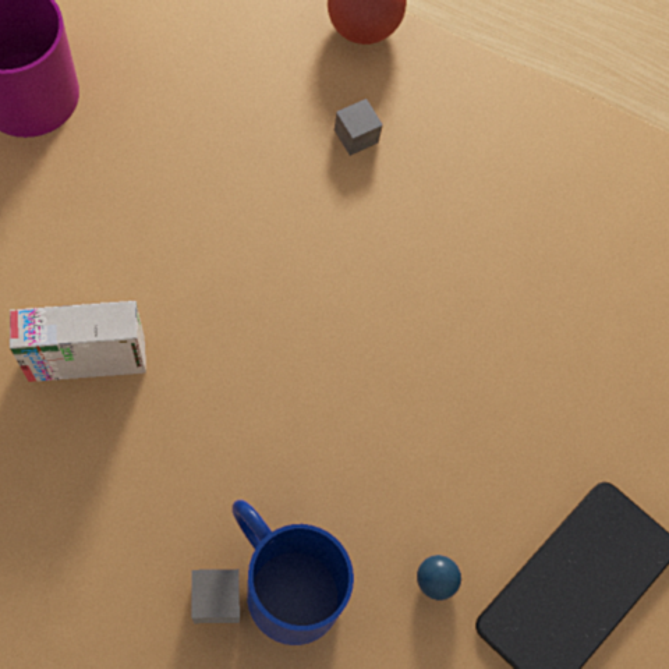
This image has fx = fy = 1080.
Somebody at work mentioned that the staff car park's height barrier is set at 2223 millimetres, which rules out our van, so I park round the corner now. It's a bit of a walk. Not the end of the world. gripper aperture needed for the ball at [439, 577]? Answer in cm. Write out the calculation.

Distance from the camera ≈ 74.0 cm
Edge pixels: (417, 577), (460, 577)
Span in the image = 460 - 417 = 43 px
Actual span = distance from the camera · span in the image / focal length = 74.0 · 43 / 1080 = 2.9 cm
